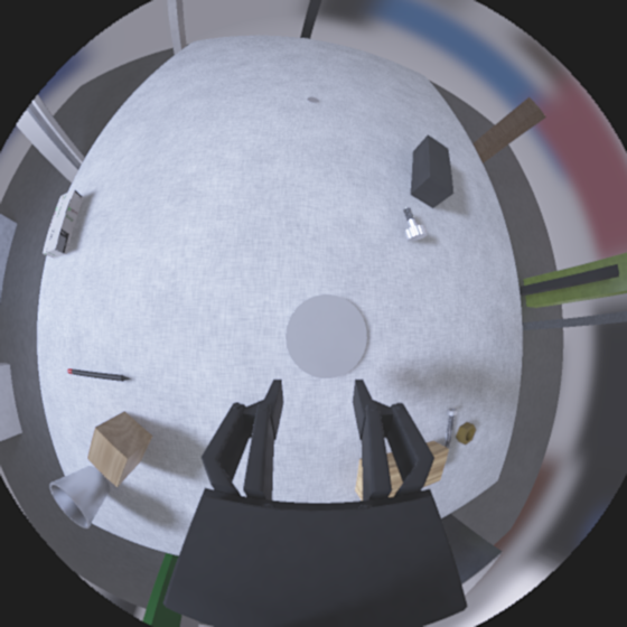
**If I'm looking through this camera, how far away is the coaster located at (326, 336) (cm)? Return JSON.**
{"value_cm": 22.6}

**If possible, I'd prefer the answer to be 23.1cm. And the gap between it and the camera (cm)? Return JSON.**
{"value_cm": 22.6}

